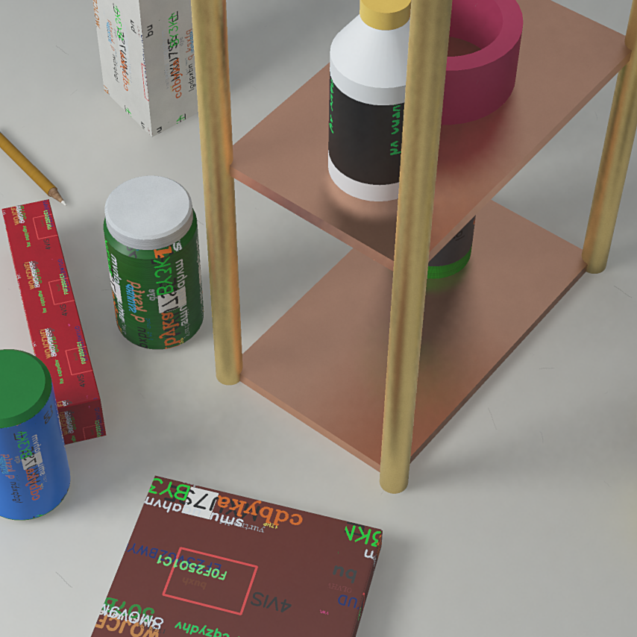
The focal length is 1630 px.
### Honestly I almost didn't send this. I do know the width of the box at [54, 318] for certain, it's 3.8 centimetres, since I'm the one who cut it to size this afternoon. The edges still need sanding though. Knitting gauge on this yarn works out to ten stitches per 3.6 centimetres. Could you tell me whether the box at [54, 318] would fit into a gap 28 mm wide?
no

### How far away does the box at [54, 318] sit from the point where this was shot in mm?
1212

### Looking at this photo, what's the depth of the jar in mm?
1164

